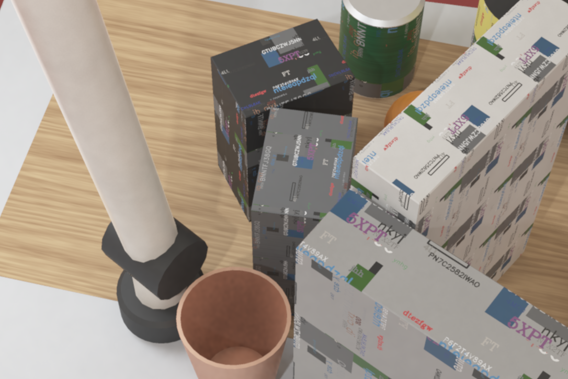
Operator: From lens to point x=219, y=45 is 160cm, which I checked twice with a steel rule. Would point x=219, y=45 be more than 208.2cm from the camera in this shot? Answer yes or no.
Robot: no
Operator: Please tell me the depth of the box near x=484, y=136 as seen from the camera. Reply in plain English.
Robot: Measured from the camera, the box near x=484, y=136 is 102.1cm away.
